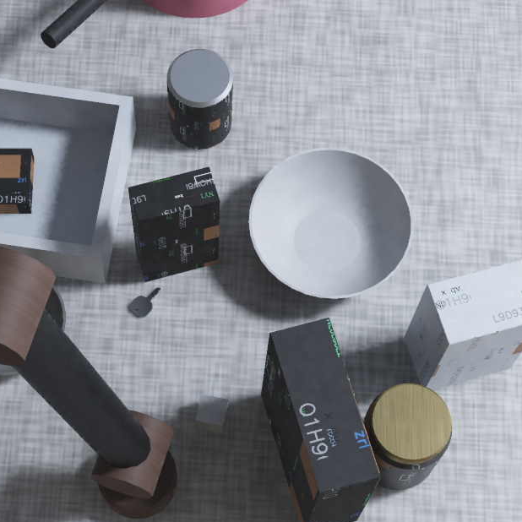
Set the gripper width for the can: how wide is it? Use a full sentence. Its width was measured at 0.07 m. The width across the can works out to 0.07 m.
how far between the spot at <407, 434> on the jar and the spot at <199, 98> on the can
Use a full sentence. The vector from the spot at <407, 434> on the jar to the spot at <199, 98> on the can has a length of 0.43 m.
